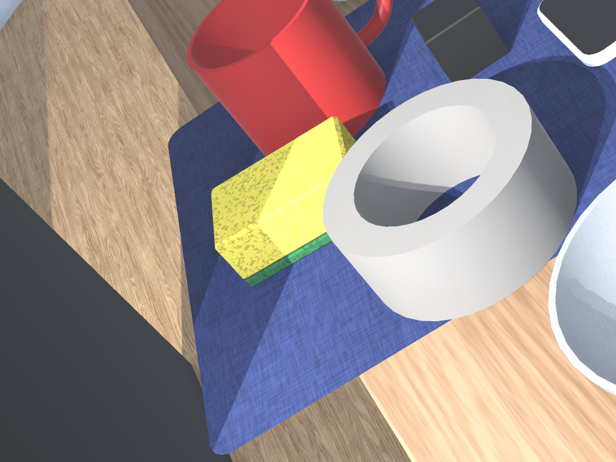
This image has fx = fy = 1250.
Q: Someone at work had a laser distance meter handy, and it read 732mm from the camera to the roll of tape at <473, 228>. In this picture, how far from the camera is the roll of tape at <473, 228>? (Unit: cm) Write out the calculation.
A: Distance from the camera = 73.2 cm (as stated)
So the depth is 73.2 cm.
